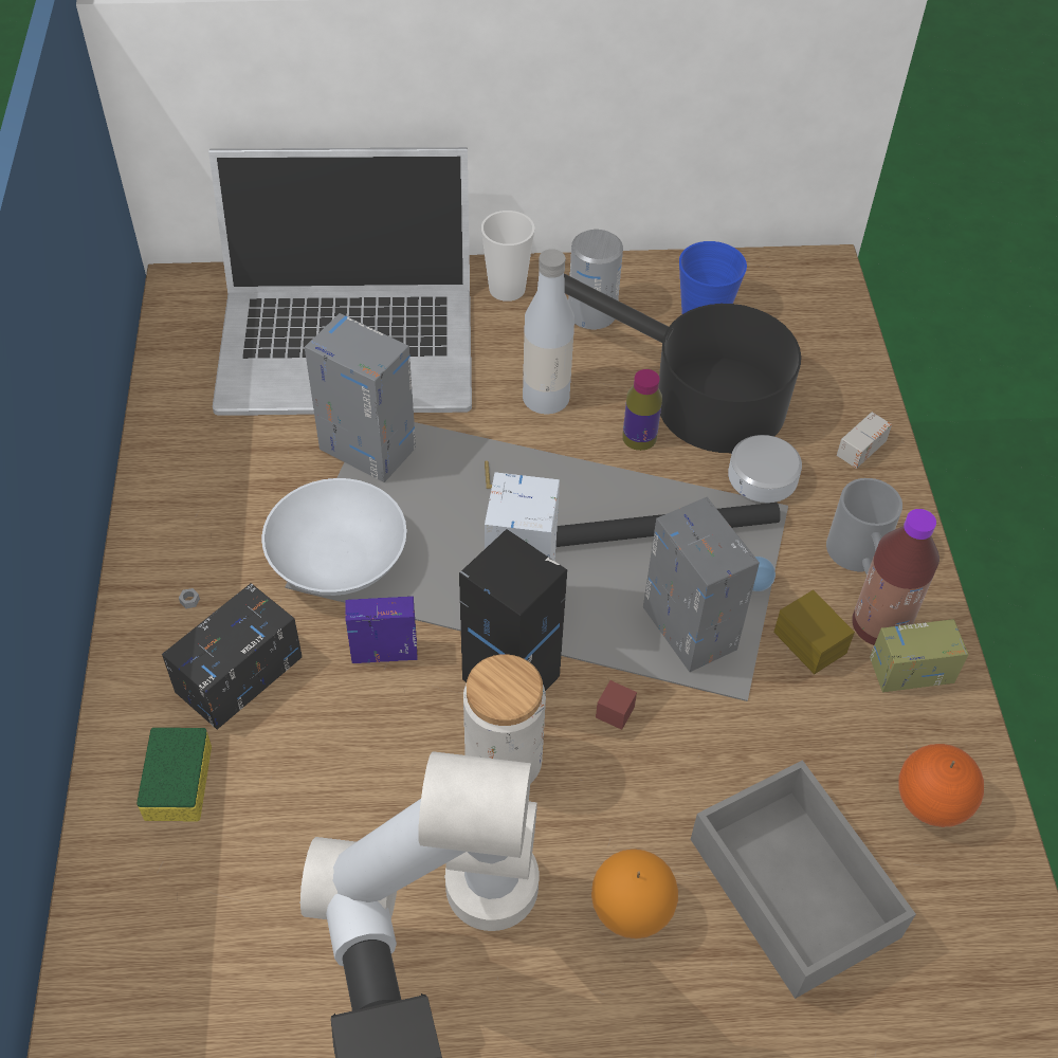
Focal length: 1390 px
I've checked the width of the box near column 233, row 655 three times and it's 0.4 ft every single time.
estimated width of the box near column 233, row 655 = 0.4 ft
